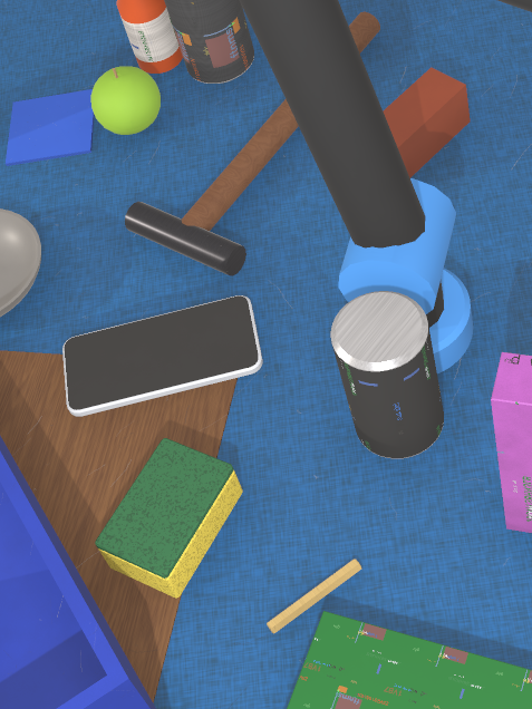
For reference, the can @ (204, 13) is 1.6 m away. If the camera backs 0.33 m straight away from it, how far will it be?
1.93 m.

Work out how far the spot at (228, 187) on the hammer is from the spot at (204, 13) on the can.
0.224 m.

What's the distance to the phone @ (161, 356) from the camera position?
1.451 m.

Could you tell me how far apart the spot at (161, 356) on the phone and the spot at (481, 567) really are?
0.417 m.

